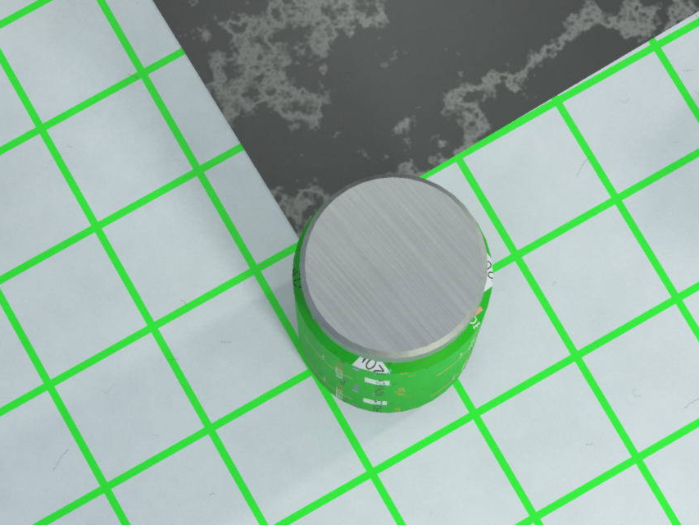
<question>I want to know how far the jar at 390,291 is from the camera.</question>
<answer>85.9 centimetres</answer>
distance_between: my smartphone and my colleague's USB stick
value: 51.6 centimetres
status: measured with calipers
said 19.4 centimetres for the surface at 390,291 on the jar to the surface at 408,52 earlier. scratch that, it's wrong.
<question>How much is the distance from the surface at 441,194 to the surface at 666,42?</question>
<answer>20.1 centimetres</answer>
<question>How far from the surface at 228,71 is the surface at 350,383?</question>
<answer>17 centimetres</answer>
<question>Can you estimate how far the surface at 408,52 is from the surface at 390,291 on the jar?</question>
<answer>19.1 centimetres</answer>
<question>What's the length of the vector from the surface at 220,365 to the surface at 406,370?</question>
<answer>14.3 centimetres</answer>
